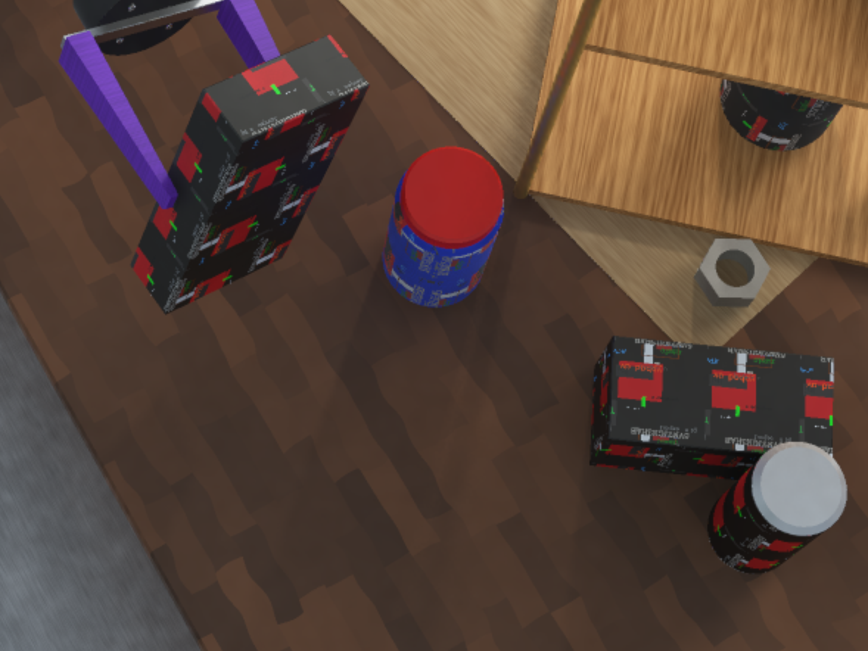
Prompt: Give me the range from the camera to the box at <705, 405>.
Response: 1.38 meters

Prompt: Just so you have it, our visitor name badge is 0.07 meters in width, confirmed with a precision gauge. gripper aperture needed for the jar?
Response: 0.06 meters

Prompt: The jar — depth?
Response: 1.35 meters

